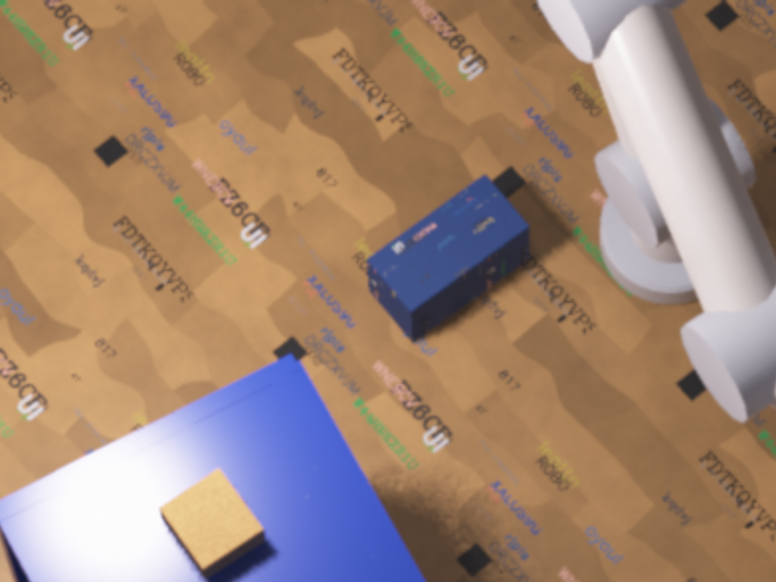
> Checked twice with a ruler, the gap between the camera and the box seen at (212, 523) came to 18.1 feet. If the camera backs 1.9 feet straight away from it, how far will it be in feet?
20 feet.
